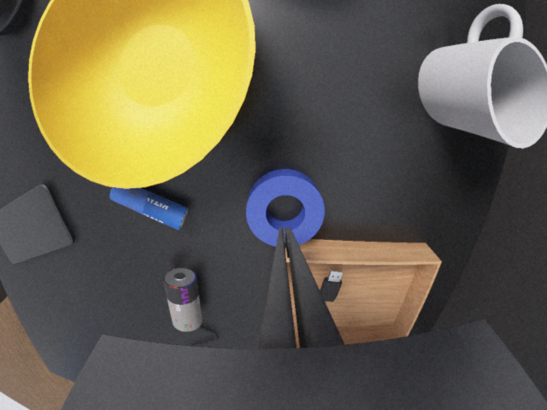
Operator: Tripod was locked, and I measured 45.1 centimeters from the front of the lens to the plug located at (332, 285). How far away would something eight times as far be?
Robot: 360.8 centimeters
